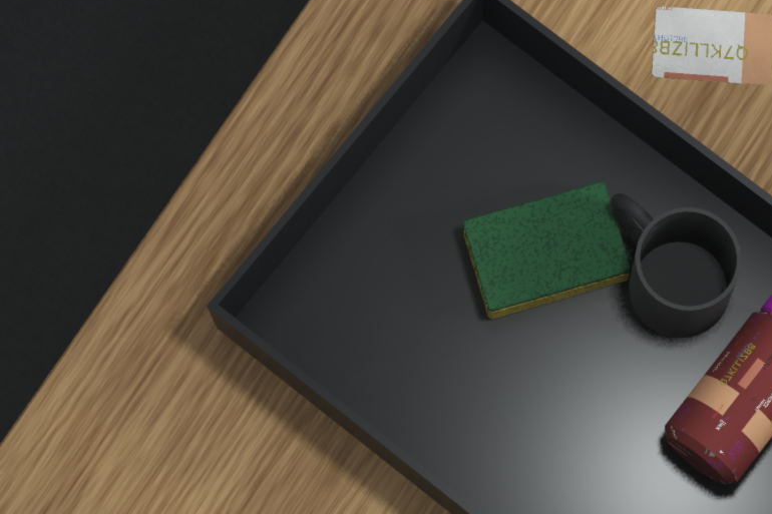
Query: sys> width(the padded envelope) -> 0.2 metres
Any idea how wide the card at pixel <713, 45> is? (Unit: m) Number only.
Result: 0.05
